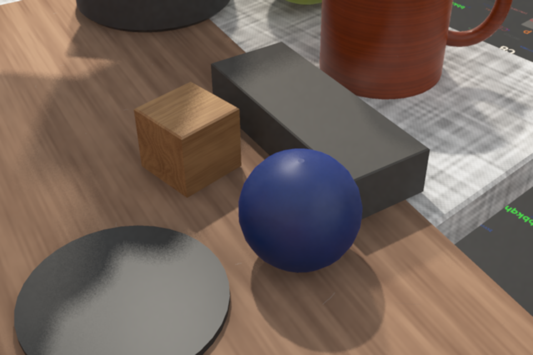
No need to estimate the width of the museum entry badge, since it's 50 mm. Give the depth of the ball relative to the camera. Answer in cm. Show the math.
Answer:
Real size ≈ 5.5 cm
Opposite edges: (238, 210), (362, 210)
Size in pixels = 362 - 238 = 124 px
Focal length ≈ 750 px
Distance from the camera = focal length · real size / size in pixels = 750 · 5.5 / 124 = 33.3 cm
